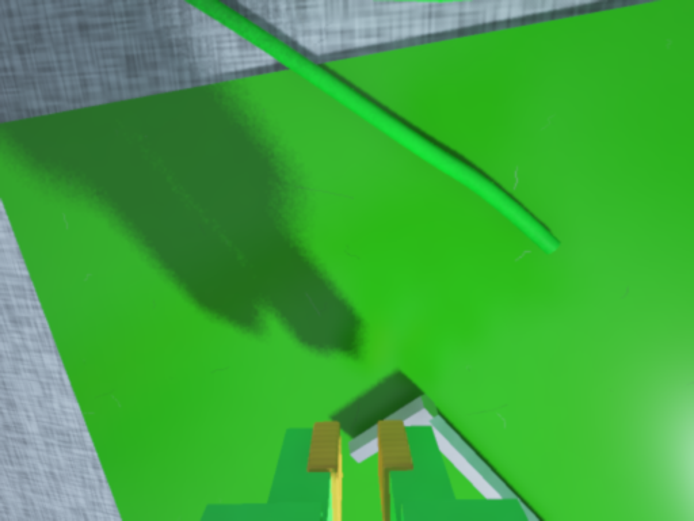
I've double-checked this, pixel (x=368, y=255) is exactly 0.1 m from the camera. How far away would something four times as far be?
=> That comes to 0.4 m.
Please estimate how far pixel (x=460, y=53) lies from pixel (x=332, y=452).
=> The 3D distance between pixel (x=460, y=53) and pixel (x=332, y=452) comes to 0.083 m.
